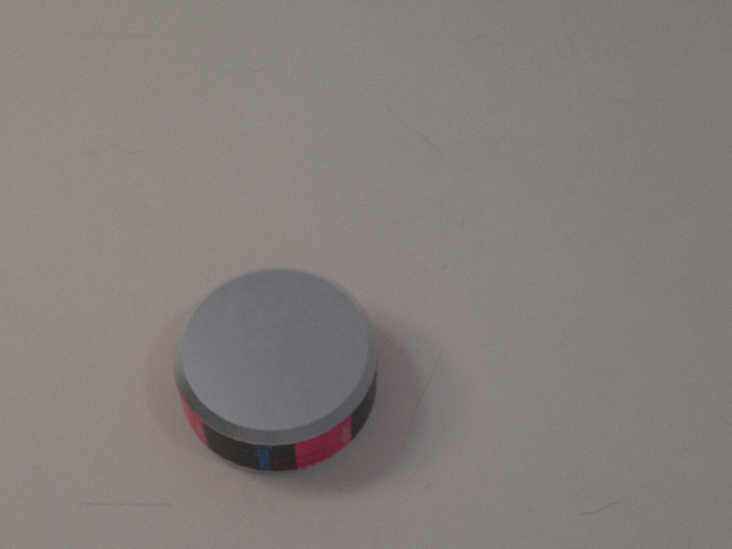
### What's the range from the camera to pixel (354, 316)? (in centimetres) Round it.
48

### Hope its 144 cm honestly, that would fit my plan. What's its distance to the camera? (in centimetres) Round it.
48

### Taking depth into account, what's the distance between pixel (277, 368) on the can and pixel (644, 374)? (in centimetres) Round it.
16

